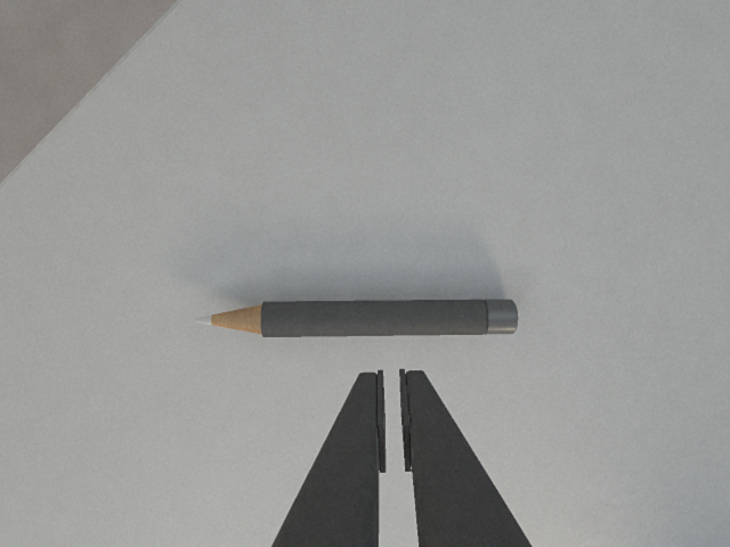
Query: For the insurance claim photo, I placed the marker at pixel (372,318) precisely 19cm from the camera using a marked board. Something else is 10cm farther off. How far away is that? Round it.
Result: 29cm
